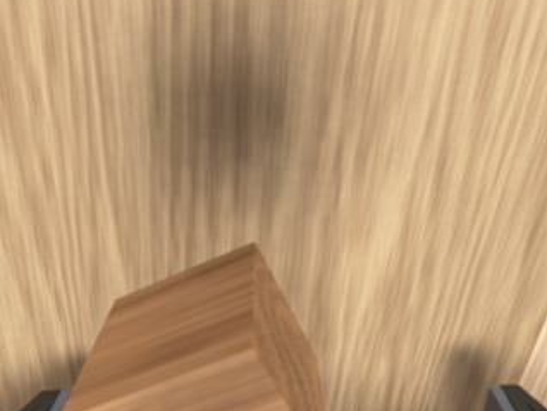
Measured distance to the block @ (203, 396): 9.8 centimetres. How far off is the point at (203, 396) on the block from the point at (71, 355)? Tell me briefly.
Straight line: 7.3 centimetres.

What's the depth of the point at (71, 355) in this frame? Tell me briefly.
The camera is 15 centimetres from the point at (71, 355).

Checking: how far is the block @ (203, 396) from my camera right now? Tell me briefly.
That's 9.8 centimetres.

